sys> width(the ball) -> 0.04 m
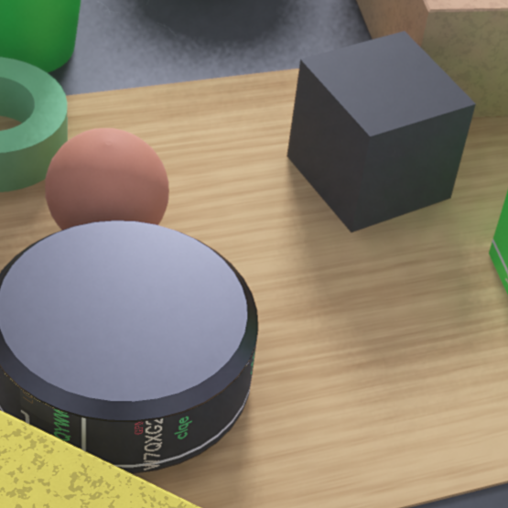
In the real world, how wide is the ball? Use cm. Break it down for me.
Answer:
True span ≈ 4.0 cm (given)
There's nothing to calculate: the width is 4.0 cm.
